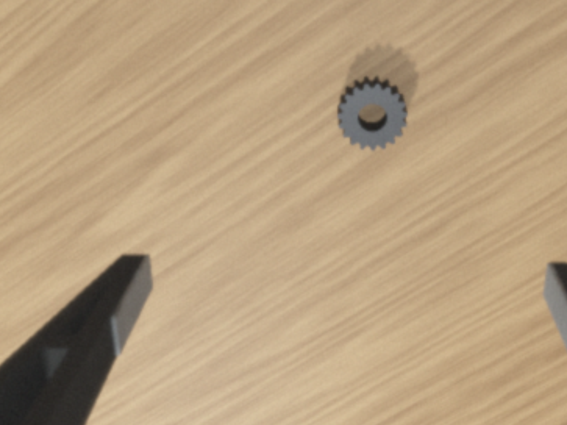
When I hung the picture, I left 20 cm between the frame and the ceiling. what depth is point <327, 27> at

Roughly 23.1 cm.

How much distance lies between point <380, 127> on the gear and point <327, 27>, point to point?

About 3.8 cm, straight-line.

